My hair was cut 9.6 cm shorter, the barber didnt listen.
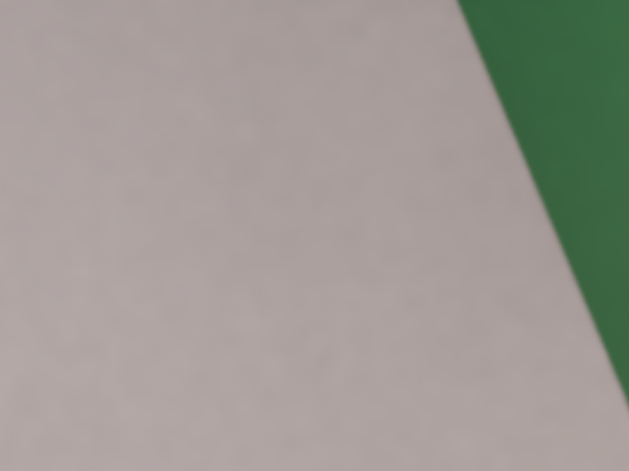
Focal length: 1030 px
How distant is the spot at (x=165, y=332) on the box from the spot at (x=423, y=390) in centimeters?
3.7 cm
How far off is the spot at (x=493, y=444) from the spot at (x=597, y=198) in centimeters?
8.4 cm
